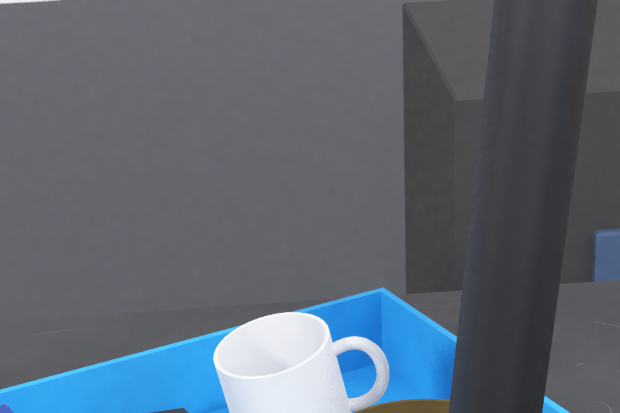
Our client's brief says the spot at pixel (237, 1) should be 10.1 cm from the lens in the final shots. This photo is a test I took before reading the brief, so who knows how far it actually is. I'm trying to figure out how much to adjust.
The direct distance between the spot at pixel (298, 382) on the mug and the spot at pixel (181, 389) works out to 24.1 cm.
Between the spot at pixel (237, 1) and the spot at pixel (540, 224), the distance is 462.4 cm.
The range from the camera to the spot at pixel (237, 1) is 542.2 cm.
